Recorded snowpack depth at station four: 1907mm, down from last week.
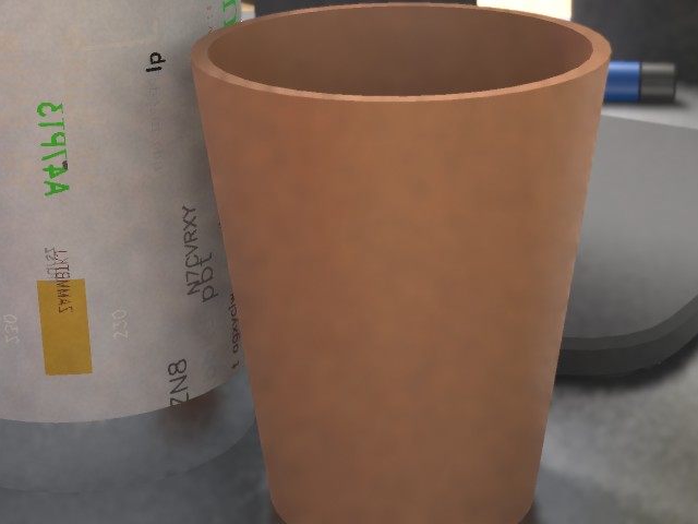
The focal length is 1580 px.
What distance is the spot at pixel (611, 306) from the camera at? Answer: about 358mm
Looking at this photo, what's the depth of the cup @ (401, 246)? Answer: about 250mm
